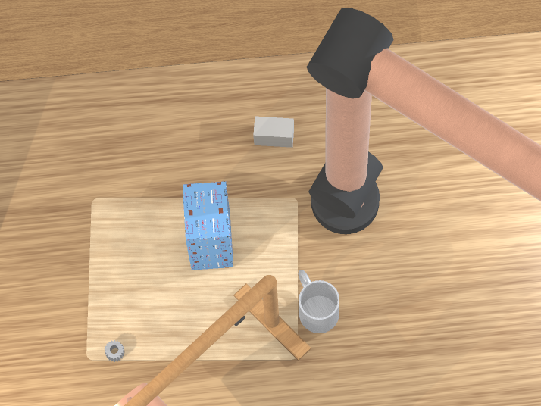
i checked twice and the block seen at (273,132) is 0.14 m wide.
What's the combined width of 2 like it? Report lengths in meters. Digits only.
0.28
